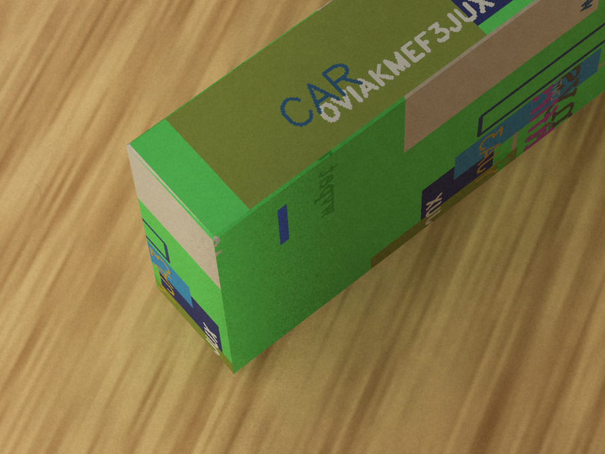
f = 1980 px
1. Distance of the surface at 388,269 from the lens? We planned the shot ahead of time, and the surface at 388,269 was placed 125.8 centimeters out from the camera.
I'll go with the given 125.8 centimeters.
